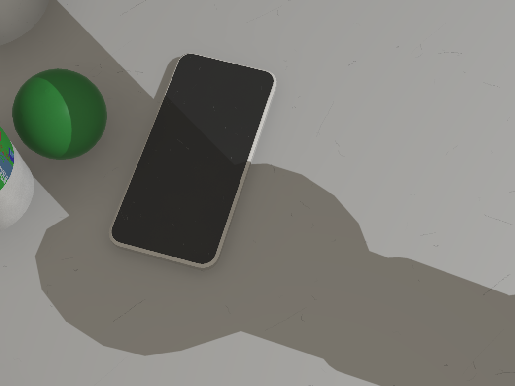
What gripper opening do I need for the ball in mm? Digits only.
55
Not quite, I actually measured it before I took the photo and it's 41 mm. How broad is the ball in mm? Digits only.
41
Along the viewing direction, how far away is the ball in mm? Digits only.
347
